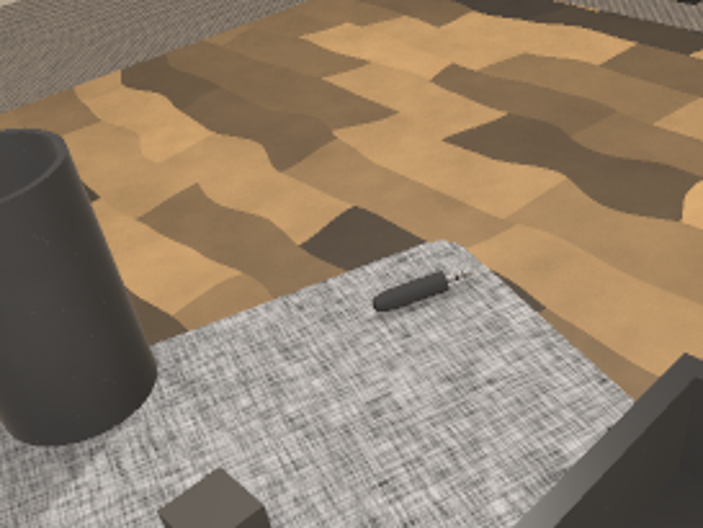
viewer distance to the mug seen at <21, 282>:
274 mm
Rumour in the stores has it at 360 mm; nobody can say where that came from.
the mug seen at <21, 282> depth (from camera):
274 mm
